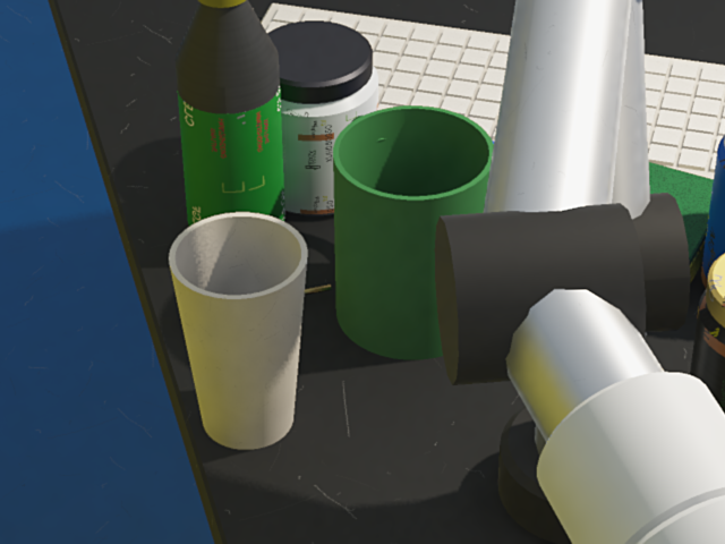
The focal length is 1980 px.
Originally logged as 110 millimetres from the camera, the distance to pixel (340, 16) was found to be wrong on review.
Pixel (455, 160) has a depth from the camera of 1090 millimetres.
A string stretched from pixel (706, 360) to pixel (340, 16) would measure 486 millimetres.
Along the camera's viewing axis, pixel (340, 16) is 1326 millimetres out.
